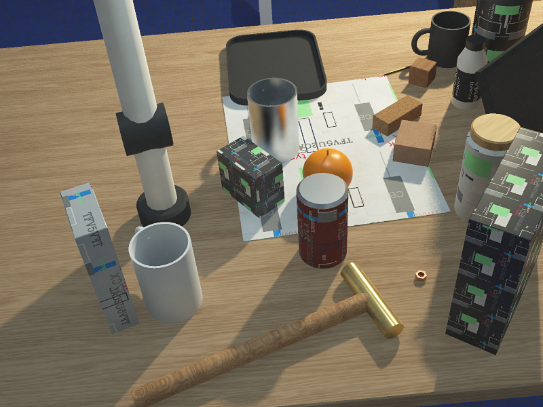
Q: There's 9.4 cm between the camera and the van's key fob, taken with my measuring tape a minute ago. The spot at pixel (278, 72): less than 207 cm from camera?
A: yes
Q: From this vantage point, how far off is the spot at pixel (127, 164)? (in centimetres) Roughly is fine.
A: 109 cm, roughly.
